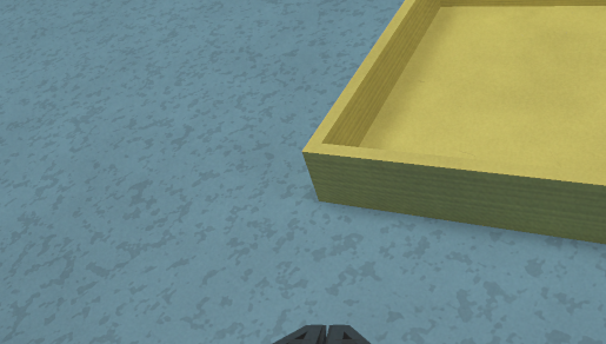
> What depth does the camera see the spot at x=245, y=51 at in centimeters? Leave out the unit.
31.2
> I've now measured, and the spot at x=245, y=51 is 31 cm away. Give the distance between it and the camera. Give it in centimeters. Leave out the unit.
31
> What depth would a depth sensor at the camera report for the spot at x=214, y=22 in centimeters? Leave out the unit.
34.7
